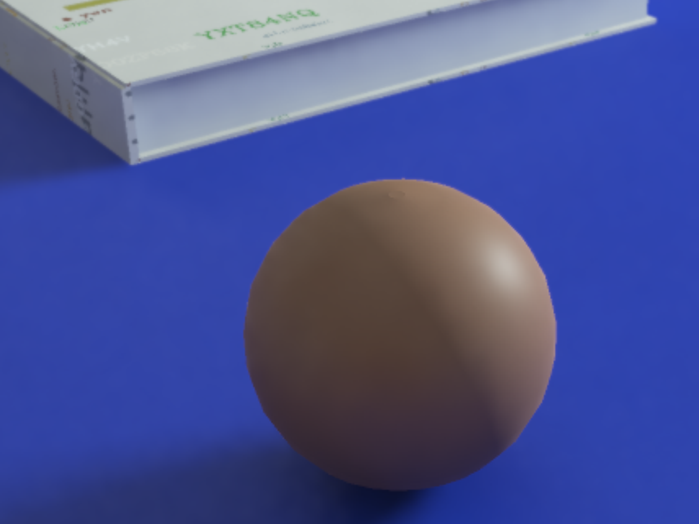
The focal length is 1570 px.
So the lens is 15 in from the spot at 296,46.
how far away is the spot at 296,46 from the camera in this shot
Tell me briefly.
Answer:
15 in from the camera.
